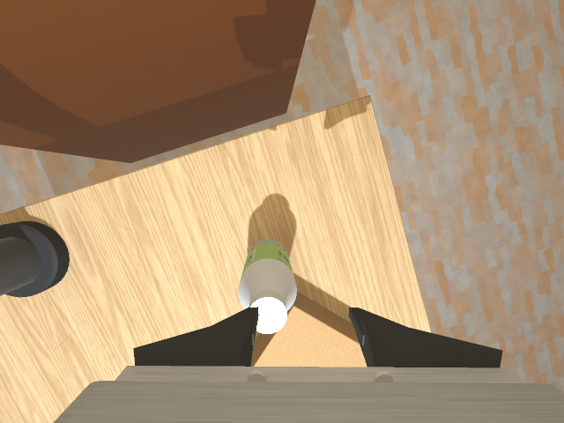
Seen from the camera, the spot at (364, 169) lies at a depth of 31.3 centimetres.
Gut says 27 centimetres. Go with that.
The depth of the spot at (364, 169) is 31.3 centimetres.
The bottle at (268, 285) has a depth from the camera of 20.2 centimetres.
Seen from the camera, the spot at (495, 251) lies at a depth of 115.4 centimetres.
